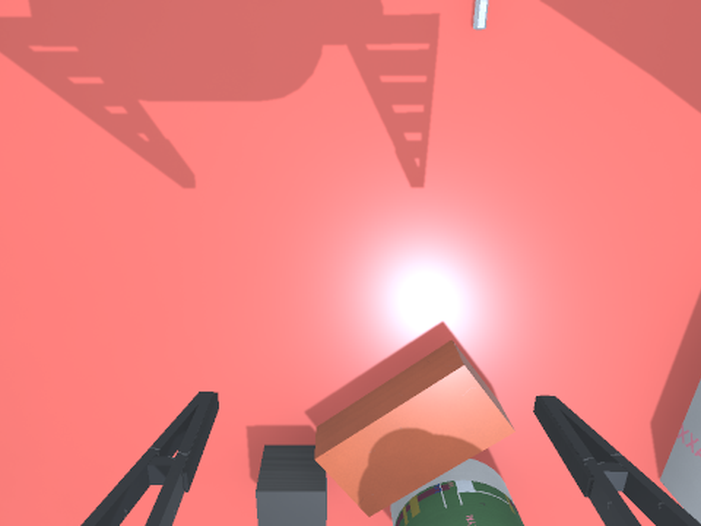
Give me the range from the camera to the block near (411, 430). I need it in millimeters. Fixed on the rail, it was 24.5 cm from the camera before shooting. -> 245 millimetres
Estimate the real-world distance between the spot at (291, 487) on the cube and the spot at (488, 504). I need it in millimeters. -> 99 millimetres
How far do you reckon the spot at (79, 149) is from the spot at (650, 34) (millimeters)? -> 254 millimetres
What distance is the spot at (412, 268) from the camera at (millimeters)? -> 246 millimetres
